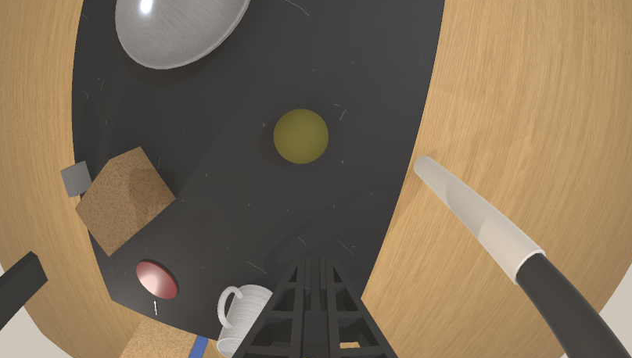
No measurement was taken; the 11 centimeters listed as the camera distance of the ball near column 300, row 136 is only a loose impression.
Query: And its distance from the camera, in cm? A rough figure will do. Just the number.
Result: 25
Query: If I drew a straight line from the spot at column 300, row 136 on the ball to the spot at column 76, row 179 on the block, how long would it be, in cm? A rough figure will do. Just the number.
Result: 40
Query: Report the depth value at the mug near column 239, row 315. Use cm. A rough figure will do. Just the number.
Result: 33
